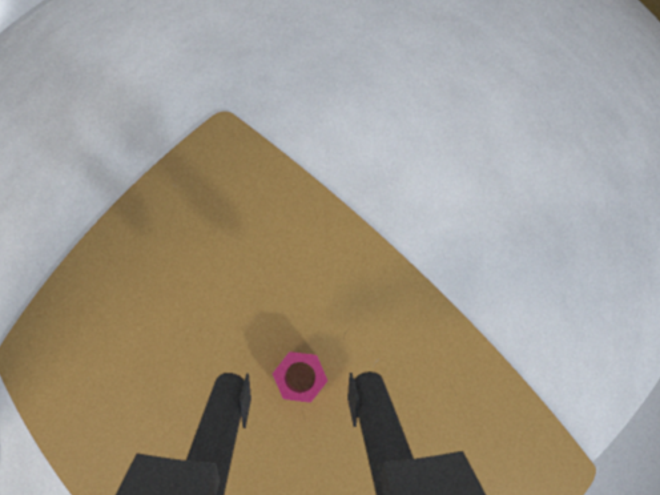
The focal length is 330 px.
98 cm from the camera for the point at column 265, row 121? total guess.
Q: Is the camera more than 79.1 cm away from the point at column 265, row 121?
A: no
